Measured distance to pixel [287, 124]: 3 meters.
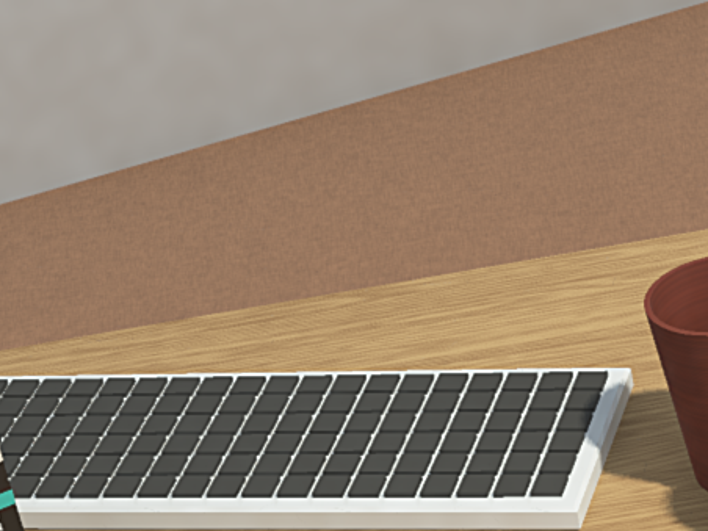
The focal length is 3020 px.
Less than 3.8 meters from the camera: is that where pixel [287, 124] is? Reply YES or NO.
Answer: YES
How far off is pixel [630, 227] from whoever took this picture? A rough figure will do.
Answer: About 2.7 meters
